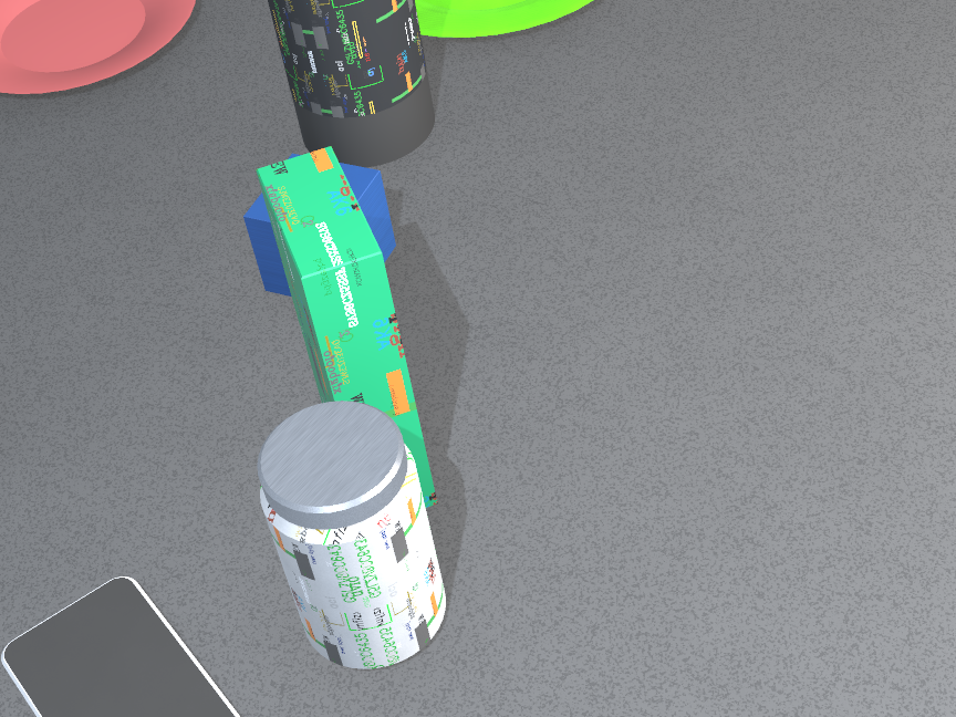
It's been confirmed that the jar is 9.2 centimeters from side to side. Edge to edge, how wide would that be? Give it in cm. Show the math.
Actual size = 9.2 cm (given)
So the width is 9.2 cm.
